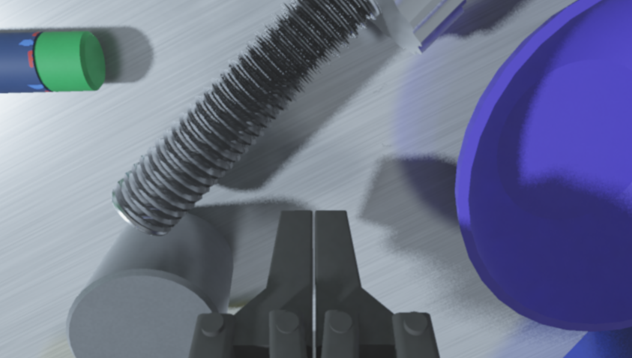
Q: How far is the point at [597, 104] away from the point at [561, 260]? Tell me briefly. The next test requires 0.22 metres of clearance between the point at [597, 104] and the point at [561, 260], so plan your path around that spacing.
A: The distance from the point at [597, 104] to the point at [561, 260] is 0.055 metres.
